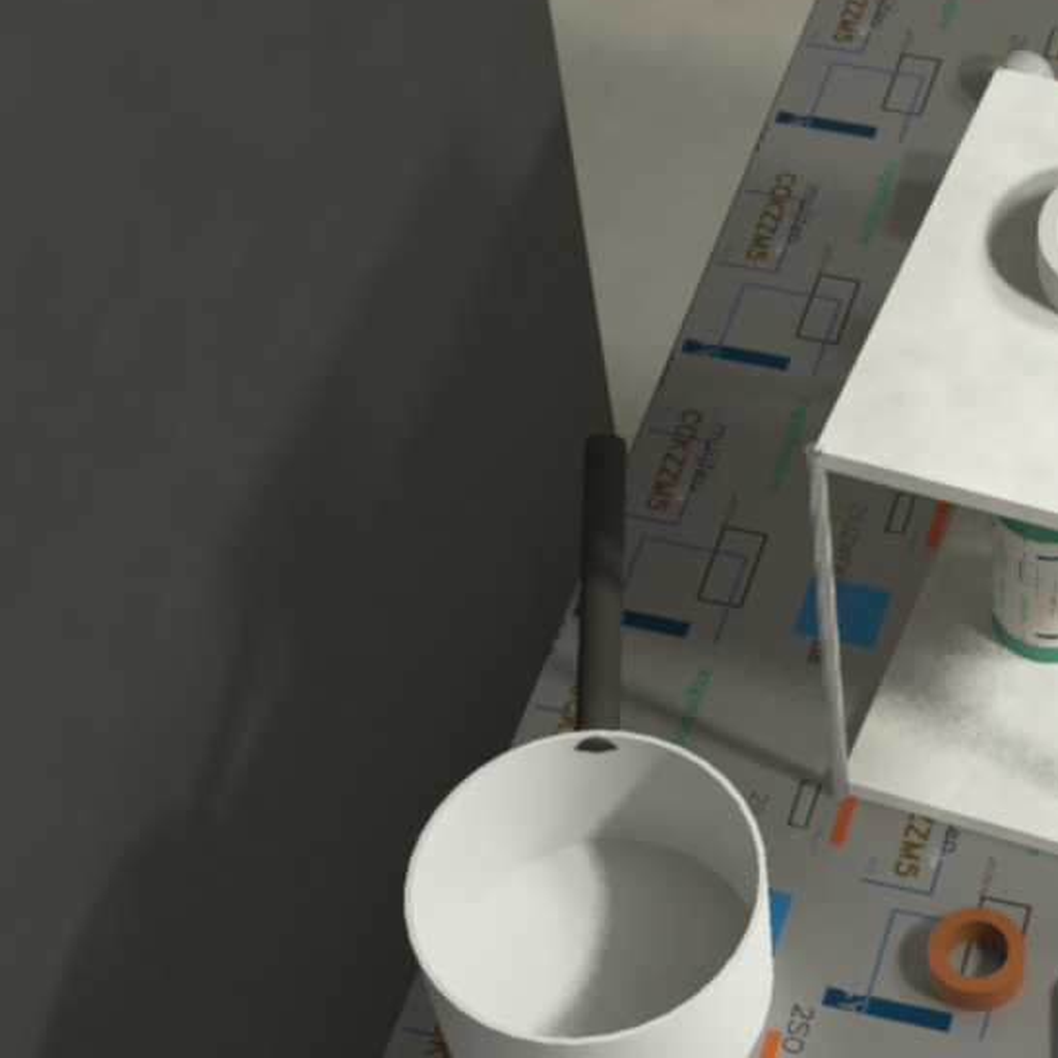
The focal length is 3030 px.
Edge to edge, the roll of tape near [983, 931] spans 0.05 m.
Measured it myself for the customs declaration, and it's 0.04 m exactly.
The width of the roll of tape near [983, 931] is 0.04 m.
